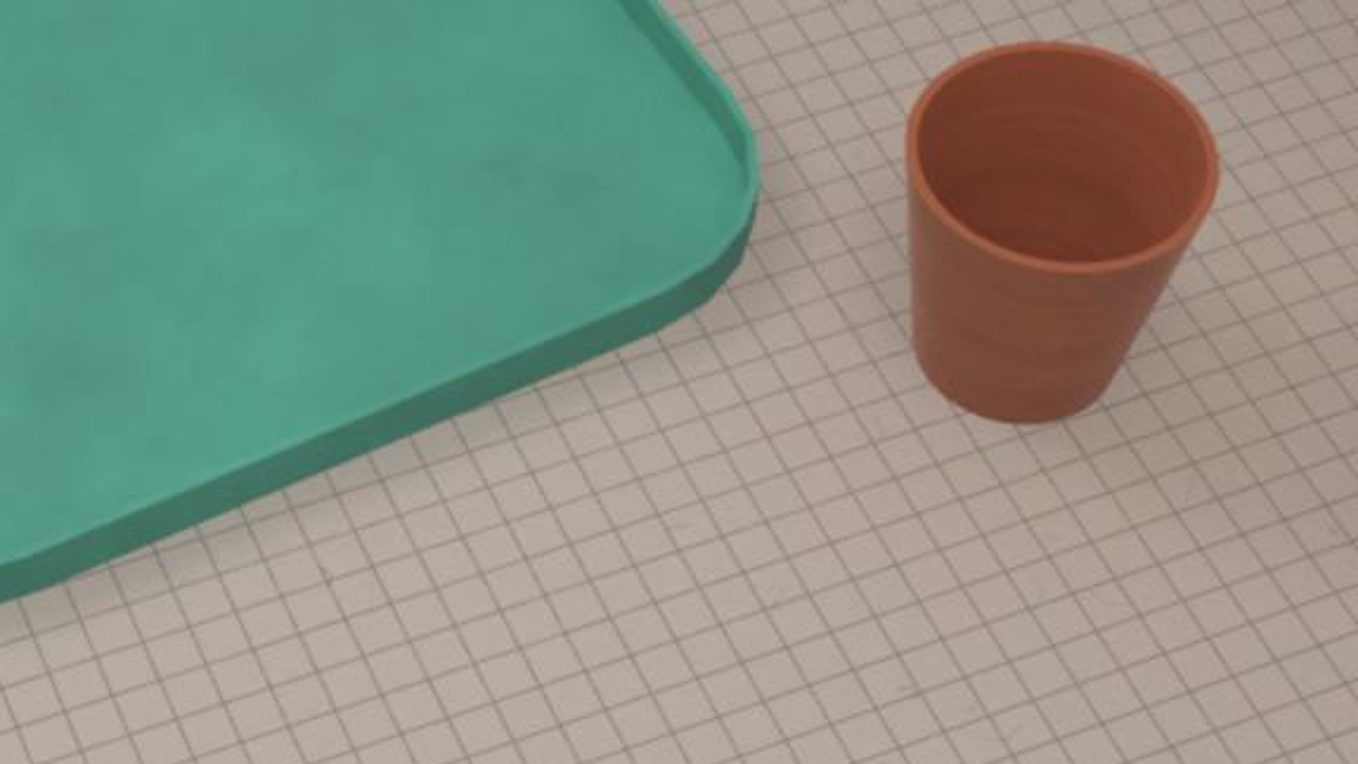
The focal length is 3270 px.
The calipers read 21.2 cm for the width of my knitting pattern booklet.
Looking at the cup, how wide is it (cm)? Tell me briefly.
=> I'd put it at 7.6 cm.
